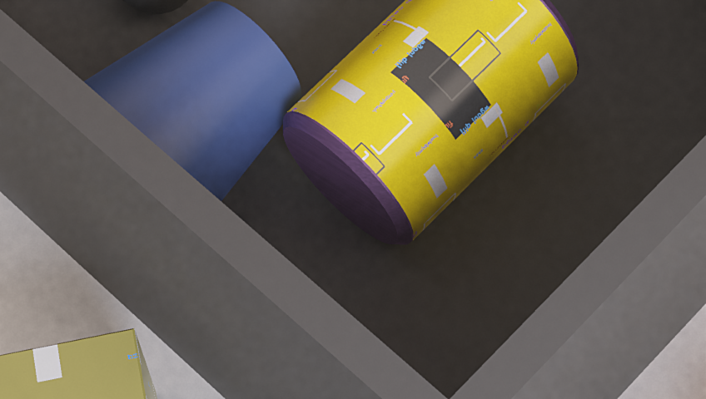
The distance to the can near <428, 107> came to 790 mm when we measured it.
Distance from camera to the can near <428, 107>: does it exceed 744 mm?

Yes.

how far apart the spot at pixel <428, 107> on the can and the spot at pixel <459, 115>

16 mm.

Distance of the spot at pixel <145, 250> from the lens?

727 mm.

